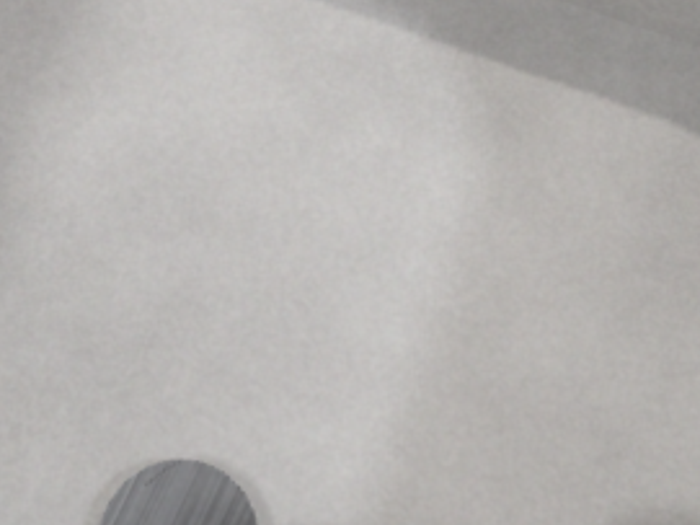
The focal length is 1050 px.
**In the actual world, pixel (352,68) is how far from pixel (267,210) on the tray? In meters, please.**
0.028 m

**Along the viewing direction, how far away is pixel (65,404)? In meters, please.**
0.15 m

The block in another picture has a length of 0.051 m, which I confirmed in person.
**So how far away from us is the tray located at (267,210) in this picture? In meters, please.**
0.16 m

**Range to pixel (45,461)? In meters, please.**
0.148 m

